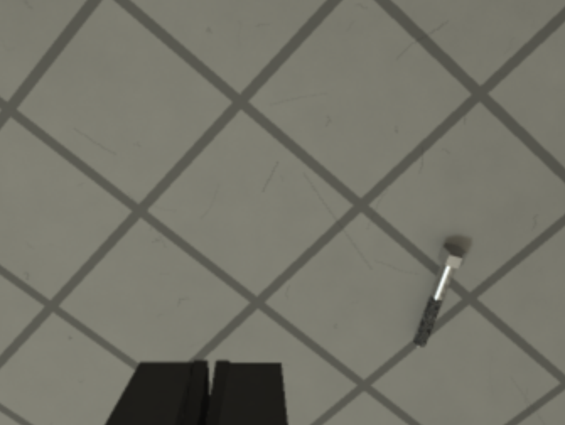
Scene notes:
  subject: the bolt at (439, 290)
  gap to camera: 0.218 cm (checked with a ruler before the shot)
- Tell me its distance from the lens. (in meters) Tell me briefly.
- That 0.218 cm doesn't fit this picture. I'd estimate 0.218 m.
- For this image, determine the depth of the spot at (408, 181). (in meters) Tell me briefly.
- It's about 0.21 m away.
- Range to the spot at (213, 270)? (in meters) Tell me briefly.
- 0.226 m, roughly.
